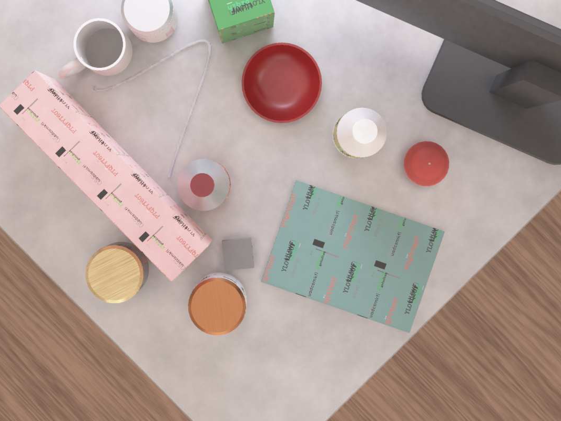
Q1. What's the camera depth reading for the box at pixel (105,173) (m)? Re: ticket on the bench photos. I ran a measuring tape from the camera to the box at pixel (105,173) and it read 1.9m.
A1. 1.9

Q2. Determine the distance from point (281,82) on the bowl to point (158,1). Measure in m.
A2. 0.22

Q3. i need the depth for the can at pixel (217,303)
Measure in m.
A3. 1.98

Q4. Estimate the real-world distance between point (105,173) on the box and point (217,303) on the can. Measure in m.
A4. 0.23

